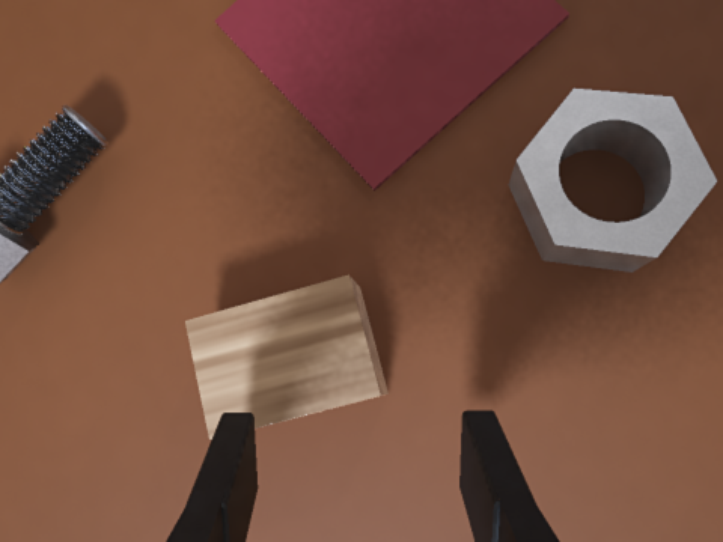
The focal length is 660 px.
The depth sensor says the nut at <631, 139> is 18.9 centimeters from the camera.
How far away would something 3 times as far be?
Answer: 56.7 centimeters.
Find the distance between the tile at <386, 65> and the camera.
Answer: 21.4 centimeters.
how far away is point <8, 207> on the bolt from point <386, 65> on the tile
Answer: 12.8 centimeters.
